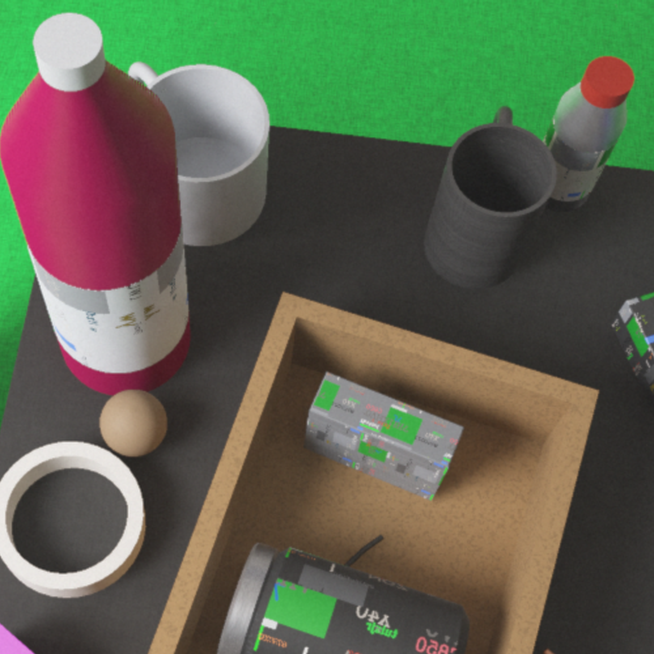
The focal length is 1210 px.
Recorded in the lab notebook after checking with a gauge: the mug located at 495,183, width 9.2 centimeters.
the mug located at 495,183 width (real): 9.2 centimeters
